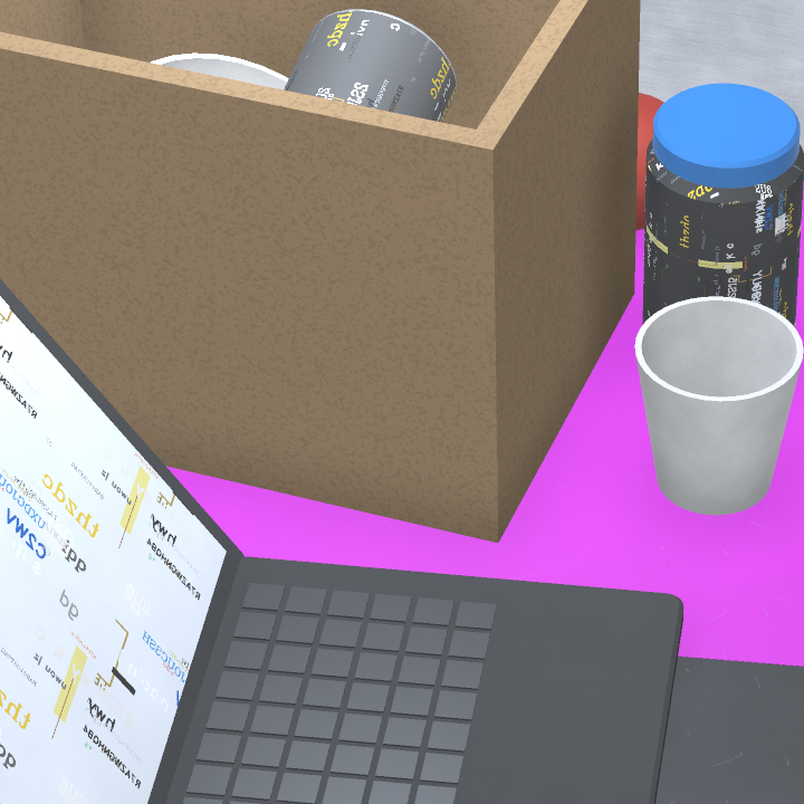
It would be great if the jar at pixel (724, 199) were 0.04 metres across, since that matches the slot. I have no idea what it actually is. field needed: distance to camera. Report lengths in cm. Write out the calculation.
Physical span ~ 7.3 cm
Edges: (646, 203), (801, 206)
Apparent span = sqrt((801 - 646)**2 + (206 - 203)**2) = 155 px
Focal length ~ 3370 px
Depth = focal length * physical span / apparent span = 3370 * 7.3 / 155 = 158.7 cm
